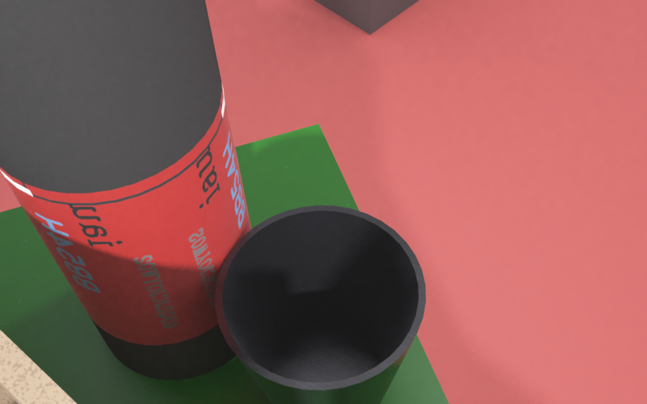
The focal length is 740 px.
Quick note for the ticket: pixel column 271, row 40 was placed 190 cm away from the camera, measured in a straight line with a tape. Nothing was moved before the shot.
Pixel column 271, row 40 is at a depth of 190 cm.
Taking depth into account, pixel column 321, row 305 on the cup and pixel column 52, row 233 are 15.7 cm apart.
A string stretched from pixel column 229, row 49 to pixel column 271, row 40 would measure 11 cm.
